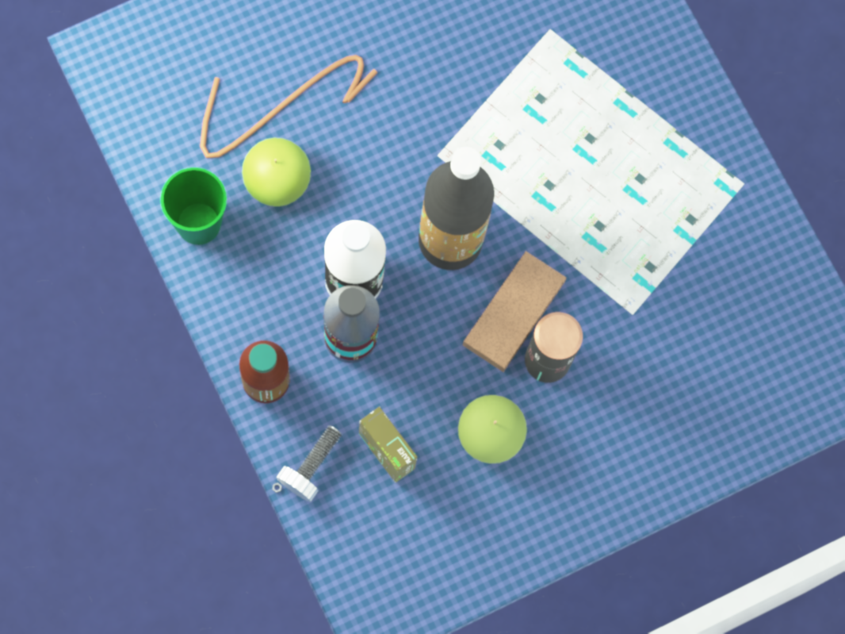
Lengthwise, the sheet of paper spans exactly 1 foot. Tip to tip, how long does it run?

1 foot

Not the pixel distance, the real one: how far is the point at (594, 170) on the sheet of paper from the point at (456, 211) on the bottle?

1 foot

